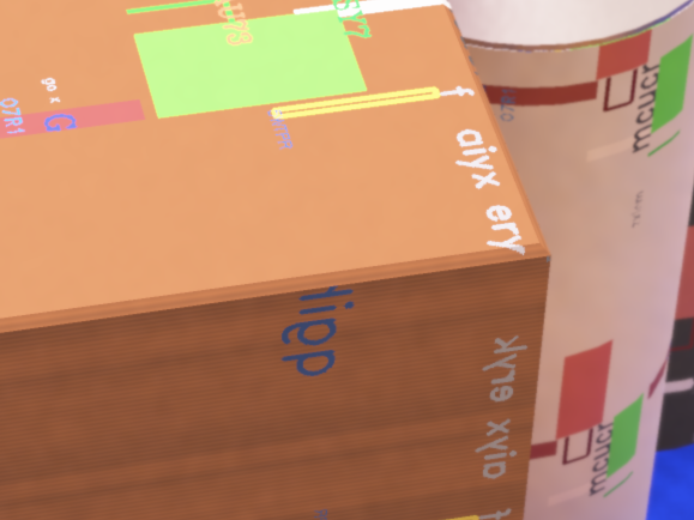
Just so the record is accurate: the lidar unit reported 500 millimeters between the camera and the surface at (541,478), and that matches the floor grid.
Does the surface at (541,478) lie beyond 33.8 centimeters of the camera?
Yes.
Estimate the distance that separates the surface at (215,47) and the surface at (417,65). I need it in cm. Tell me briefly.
Straight line: 1.9 centimeters.
